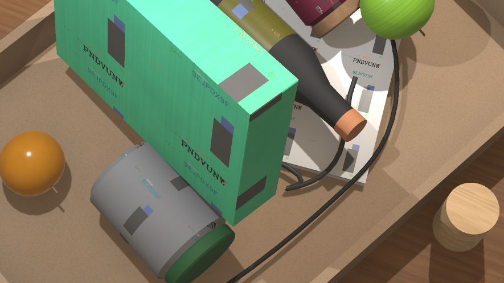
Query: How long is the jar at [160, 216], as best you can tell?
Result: 0.5 ft
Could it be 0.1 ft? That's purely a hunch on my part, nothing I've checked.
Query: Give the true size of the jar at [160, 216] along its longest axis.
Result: 0.5 ft
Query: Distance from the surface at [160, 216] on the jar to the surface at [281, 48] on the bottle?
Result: 0.7 ft
